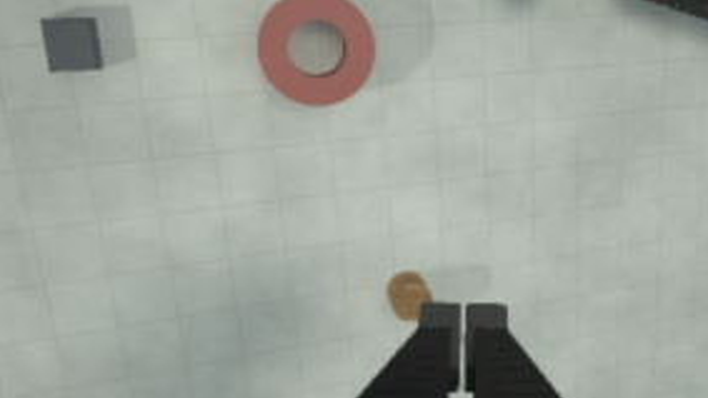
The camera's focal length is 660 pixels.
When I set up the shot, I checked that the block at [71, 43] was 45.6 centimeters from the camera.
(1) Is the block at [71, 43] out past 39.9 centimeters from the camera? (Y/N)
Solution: Y
